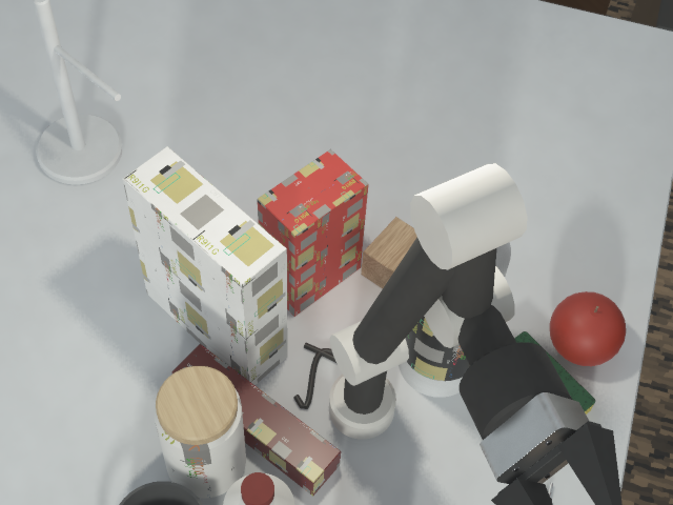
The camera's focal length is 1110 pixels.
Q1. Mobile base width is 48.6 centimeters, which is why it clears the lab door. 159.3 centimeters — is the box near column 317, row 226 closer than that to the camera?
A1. yes

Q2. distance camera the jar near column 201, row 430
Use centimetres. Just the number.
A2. 102.7

